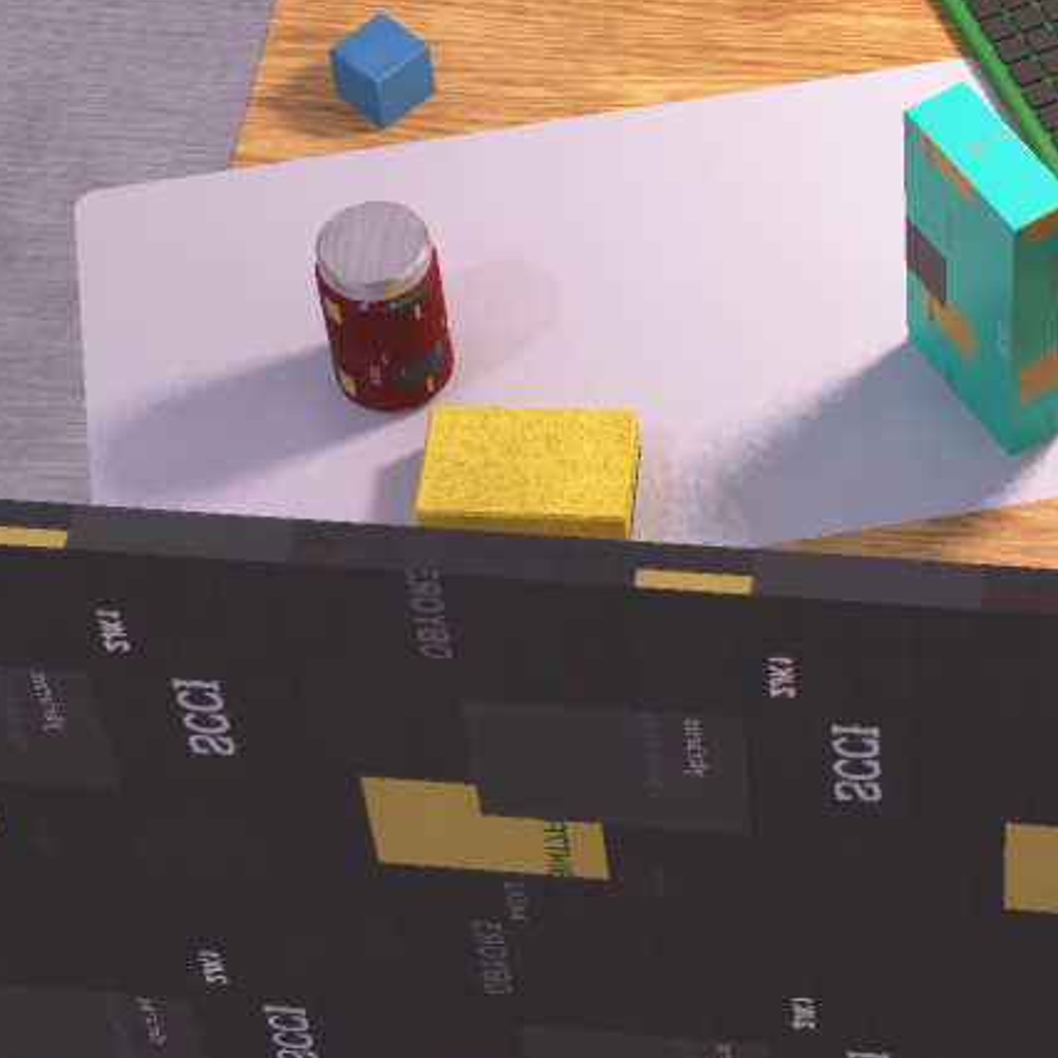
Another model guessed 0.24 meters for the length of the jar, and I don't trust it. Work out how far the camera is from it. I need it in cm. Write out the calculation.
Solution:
Real span ≈ 11.6 cm
Edges: (363, 205), (404, 407)
Apparent span = √((404 - 363)² + (407 - 205)²) = 206 px
Focal length ≈ 3730 px
Depth = focal length × real span / apparent span = 3730 × 11.6 / 206 = 210.0 cm
